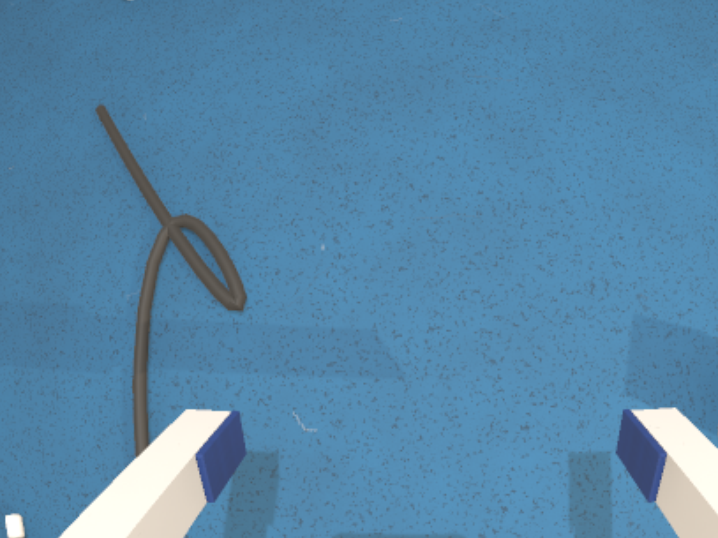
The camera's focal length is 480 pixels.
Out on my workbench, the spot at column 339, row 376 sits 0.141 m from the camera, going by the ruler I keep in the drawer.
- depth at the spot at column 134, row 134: 0.194 m
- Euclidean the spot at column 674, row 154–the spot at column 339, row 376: 0.152 m
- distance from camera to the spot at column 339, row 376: 0.141 m
